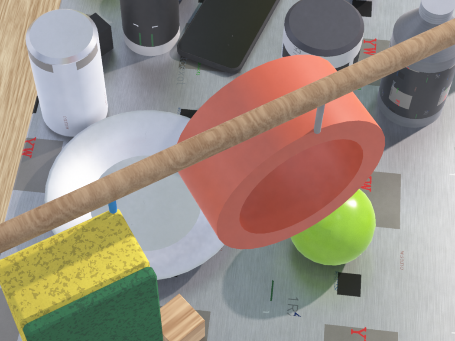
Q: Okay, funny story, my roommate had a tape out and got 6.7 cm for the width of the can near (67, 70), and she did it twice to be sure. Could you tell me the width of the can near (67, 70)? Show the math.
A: Real span ≈ 6.7 cm (your figure)
No estimate is needed, so the answer is 6.7 cm.
